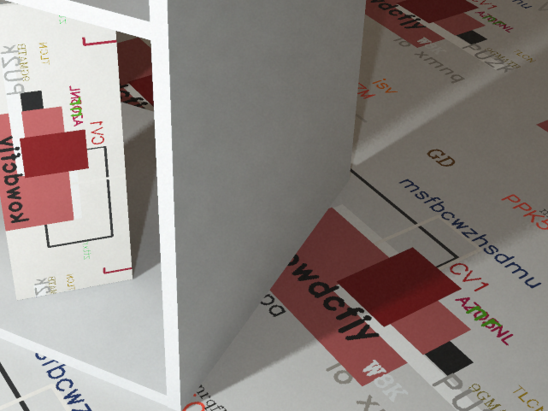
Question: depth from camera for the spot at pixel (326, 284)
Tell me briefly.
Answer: The range from the camera to the spot at pixel (326, 284) is 65.9 cm.

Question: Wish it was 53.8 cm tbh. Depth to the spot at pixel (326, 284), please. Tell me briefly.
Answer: The distance between the lens and the spot at pixel (326, 284) is 65.9 cm.

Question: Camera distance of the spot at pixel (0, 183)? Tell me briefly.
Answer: The camera is separated from the spot at pixel (0, 183) by 57 cm.

